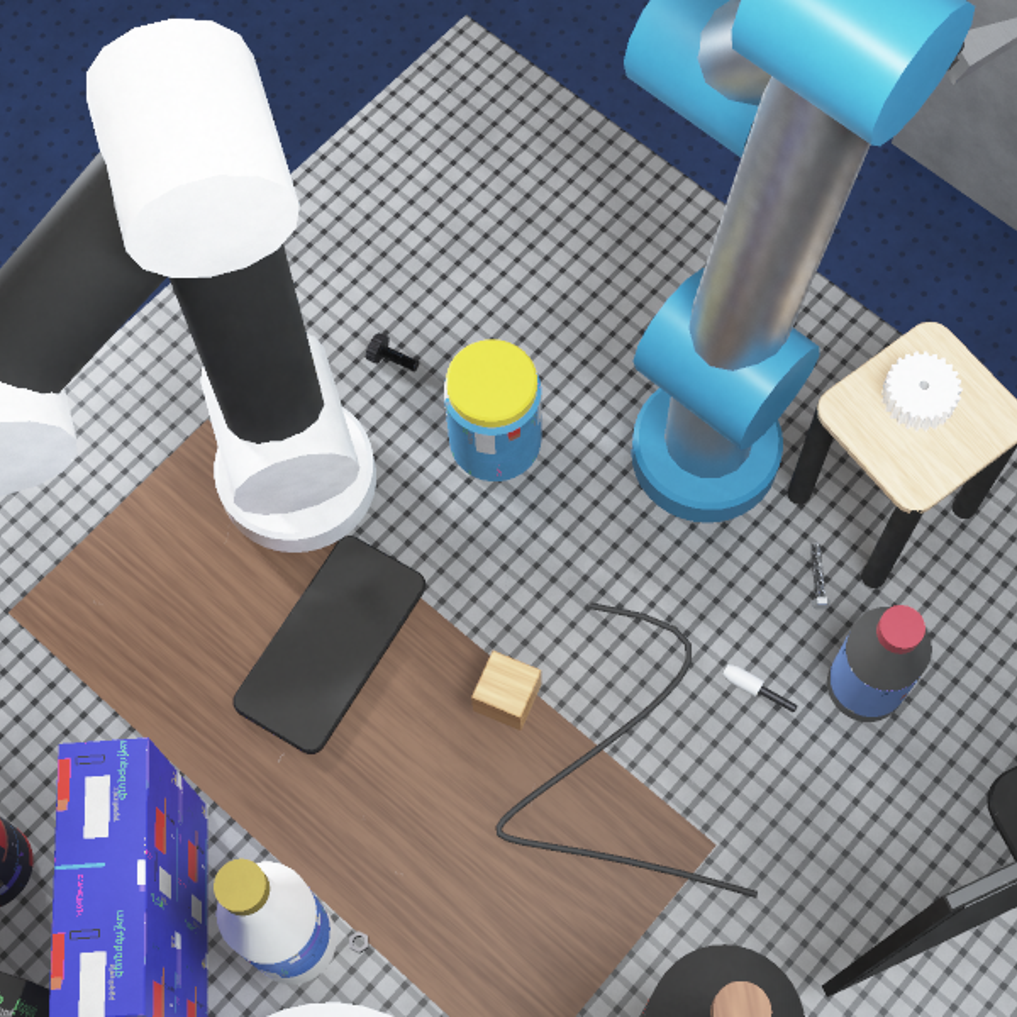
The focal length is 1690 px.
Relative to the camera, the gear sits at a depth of 114.9 centimetres.
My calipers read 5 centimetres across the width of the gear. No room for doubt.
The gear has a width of 5 centimetres.
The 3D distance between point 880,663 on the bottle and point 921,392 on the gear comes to 18.6 centimetres.
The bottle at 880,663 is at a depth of 114.9 centimetres.
